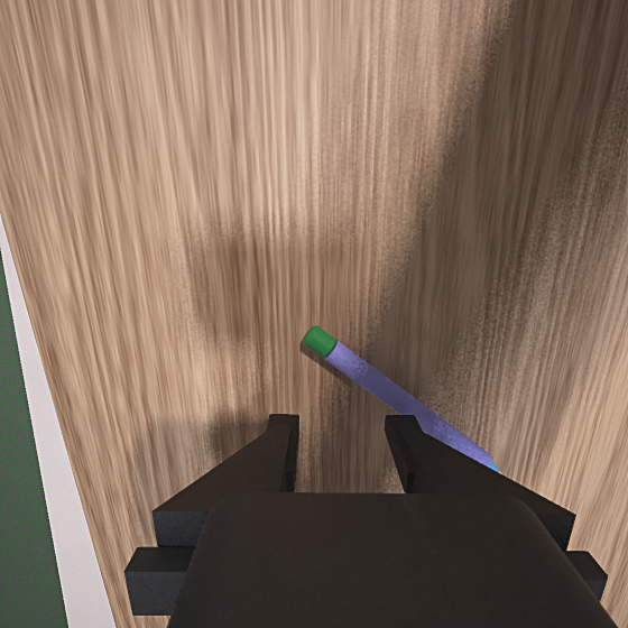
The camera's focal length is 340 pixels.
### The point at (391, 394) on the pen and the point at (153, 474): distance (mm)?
about 107mm

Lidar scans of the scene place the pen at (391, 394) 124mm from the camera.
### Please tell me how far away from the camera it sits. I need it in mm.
124mm

